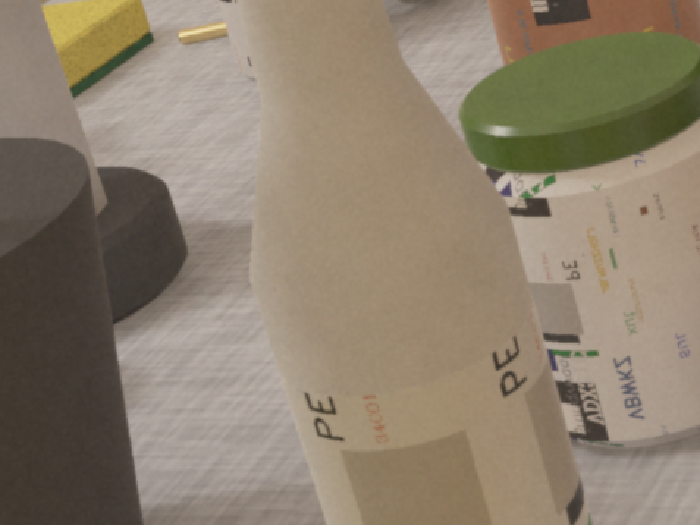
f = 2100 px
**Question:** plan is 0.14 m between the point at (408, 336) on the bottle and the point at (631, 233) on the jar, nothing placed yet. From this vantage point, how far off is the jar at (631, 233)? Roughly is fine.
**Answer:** The depth is 0.6 m.

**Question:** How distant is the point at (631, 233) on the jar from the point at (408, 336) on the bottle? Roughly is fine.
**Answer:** About 0.17 m, straight-line.

